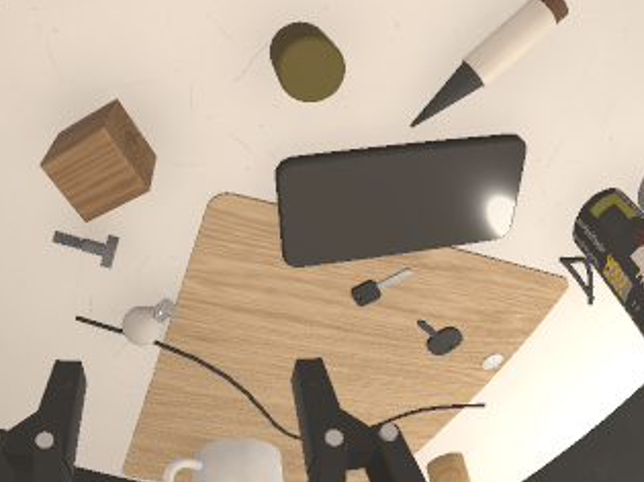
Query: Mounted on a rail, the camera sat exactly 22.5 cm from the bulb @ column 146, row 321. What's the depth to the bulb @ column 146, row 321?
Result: The depth is 22.5 cm.
